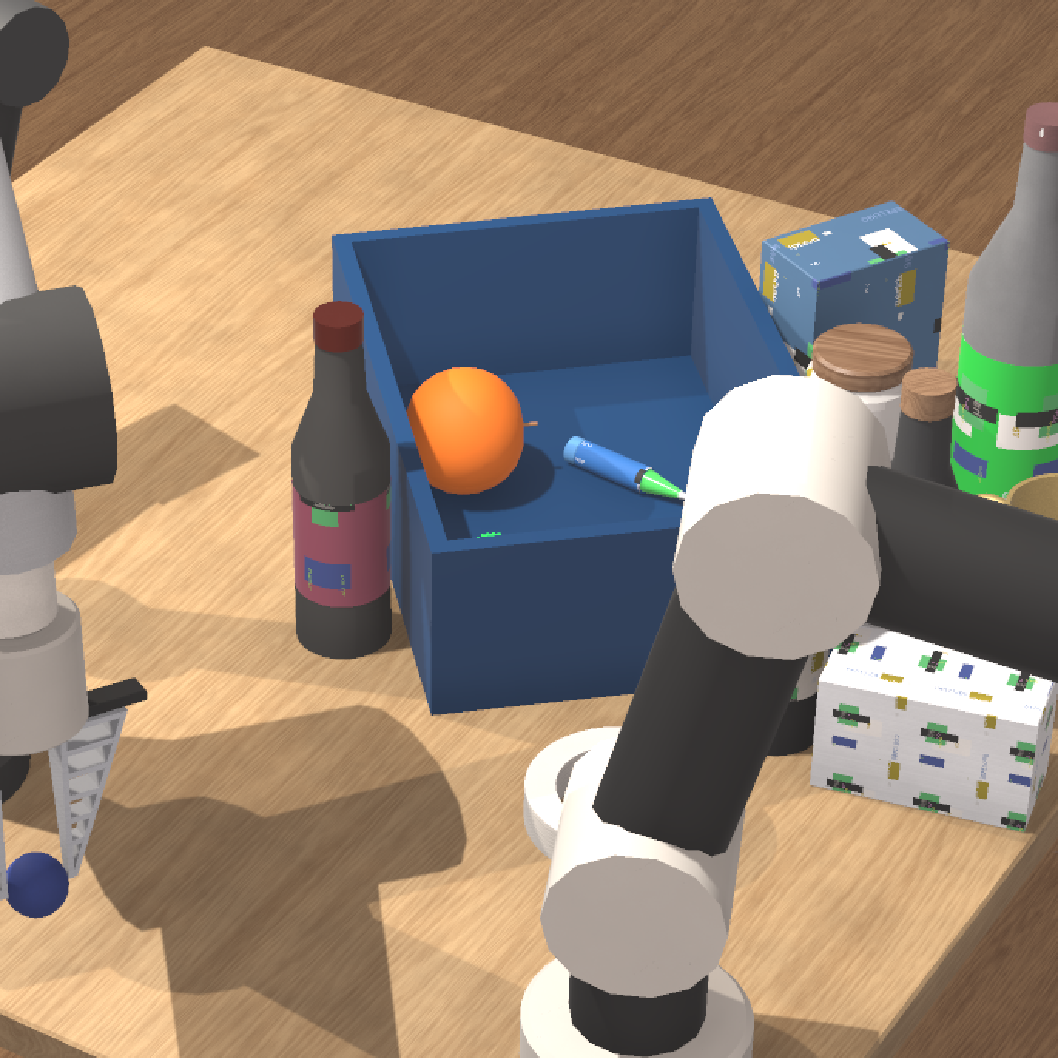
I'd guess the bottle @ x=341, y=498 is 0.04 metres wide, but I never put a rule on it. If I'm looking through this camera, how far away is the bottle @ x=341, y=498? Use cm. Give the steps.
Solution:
True size ≈ 5.8 cm
Endpoints: (292, 481), (389, 479)
Size in the image = √((389 - 292)² + (481 - 479)²) = 97 px
Focal length ≈ 3480 px
Distance from the camera = focal length · true size / size in the image = 3480 · 5.8 / 97 = 208.1 cm
